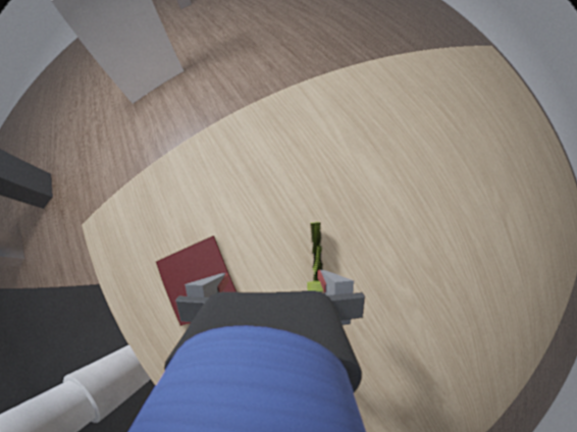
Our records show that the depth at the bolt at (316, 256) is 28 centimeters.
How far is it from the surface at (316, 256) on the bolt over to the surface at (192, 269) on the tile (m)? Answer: 0.172 m.
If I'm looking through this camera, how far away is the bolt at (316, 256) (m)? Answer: 0.28 m.
